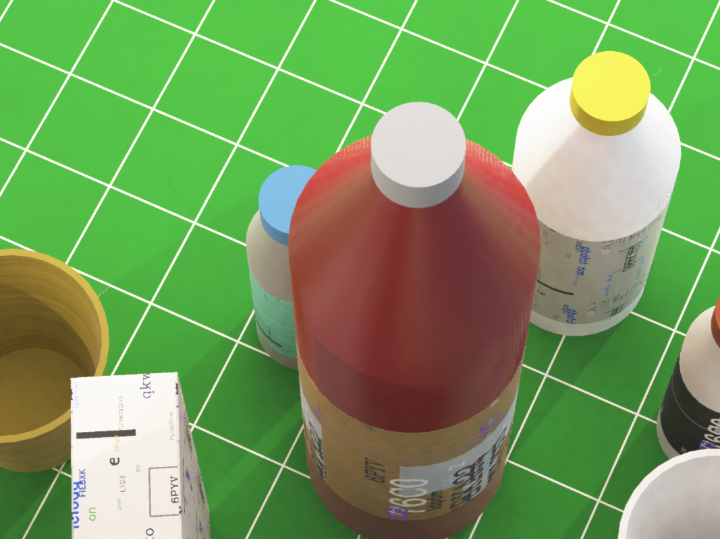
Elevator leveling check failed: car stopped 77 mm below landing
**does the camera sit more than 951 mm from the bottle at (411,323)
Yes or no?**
No.

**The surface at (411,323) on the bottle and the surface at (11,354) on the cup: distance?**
Approx. 310 mm.

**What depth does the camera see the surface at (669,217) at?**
Approx. 1057 mm.

